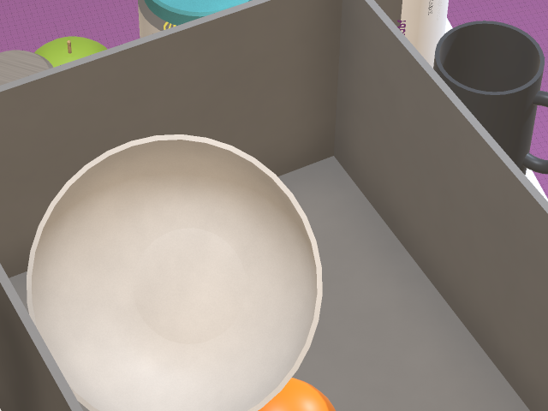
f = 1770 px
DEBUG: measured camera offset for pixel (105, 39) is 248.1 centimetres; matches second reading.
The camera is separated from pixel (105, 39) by 248.1 centimetres.
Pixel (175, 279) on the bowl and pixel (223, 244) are 3.6 centimetres apart.
